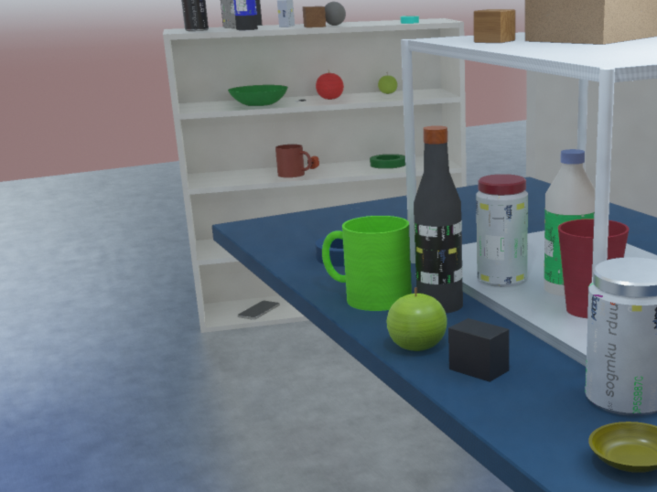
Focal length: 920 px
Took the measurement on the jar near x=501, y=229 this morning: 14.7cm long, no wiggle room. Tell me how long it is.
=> 14.7cm
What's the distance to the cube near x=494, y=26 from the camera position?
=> 117cm
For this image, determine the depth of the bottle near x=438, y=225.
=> 113.6cm
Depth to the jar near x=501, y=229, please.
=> 119.3cm
